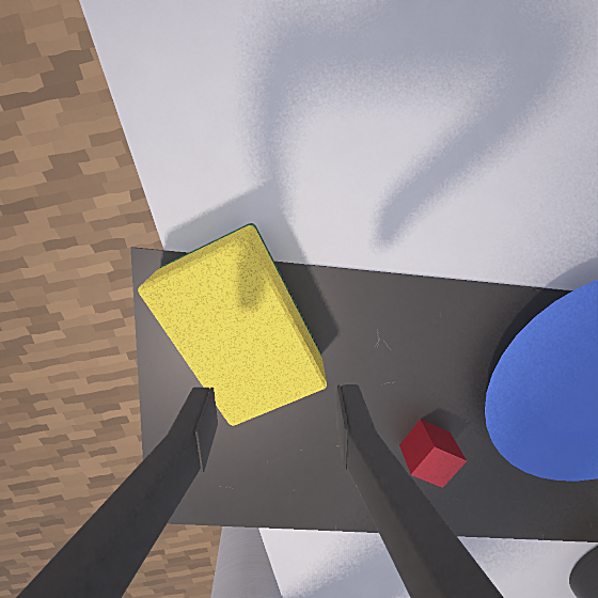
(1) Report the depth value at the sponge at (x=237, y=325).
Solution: 8 inches.
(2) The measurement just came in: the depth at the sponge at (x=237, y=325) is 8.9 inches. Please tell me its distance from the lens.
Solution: 8.9 inches.
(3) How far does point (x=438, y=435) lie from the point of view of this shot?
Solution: 12 inches.
